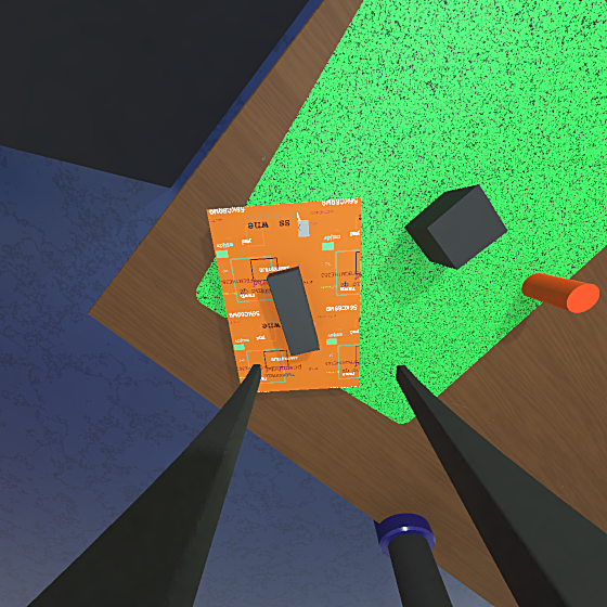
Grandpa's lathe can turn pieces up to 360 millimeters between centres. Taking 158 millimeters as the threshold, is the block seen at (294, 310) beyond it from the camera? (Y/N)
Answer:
Y
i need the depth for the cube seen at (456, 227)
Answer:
approx. 187 millimeters
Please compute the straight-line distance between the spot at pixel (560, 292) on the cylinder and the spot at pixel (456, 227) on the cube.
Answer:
approx. 127 millimeters
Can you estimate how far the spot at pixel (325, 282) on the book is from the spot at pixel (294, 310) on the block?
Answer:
approx. 42 millimeters
